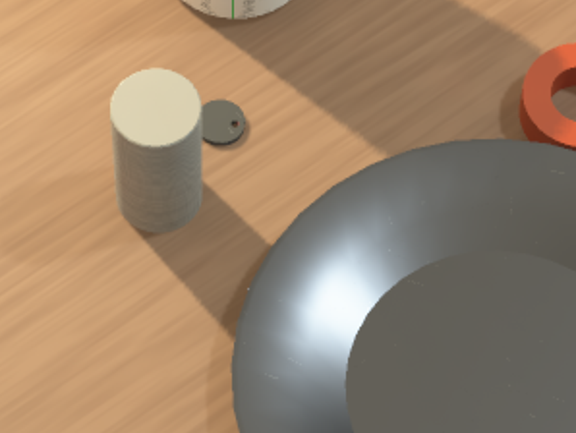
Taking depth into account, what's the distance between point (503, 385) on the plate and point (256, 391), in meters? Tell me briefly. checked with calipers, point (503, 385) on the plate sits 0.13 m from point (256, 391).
The answer is 0.13 m.
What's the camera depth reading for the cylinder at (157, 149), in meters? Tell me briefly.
Depth: 1.44 m.
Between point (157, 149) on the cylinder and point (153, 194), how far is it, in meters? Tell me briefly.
0.05 m
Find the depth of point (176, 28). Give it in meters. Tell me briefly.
1.58 m from the camera.
